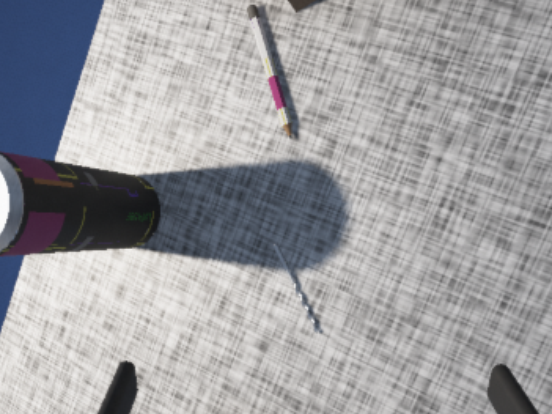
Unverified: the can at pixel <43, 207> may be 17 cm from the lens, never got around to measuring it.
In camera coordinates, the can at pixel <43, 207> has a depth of 25 cm.
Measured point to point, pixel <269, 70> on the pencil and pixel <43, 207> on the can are 16 cm apart.
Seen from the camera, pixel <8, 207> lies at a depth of 24 cm.
